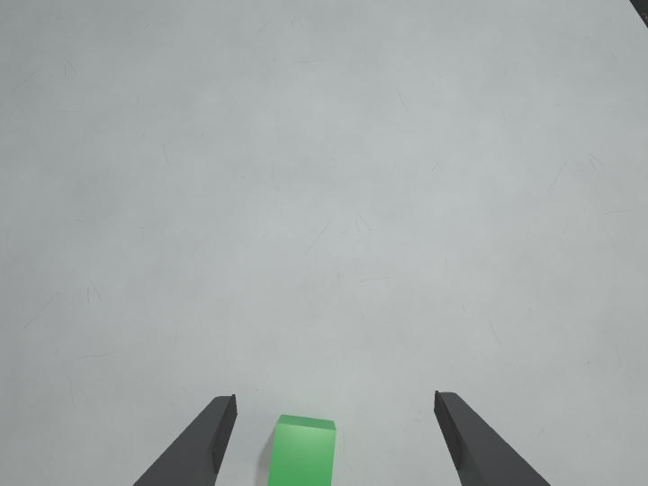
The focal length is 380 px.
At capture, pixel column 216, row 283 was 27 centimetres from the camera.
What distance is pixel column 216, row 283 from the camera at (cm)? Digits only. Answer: 27
